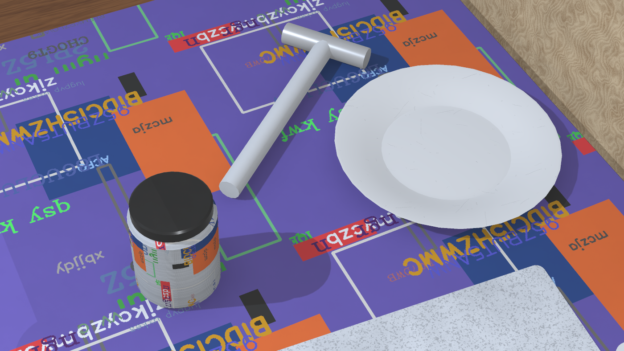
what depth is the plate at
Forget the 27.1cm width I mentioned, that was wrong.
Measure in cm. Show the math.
Actual size ≈ 25.7 cm
Endpoints: (335, 126), (560, 167)
Size in pixels = √((560 - 335)² + (167 - 126)²) = 229 px
Focal length ≈ 1120 px
Distance from the camera = focal length · actual size / size in pixels = 1120 · 25.7 / 229 = 125.7 cm
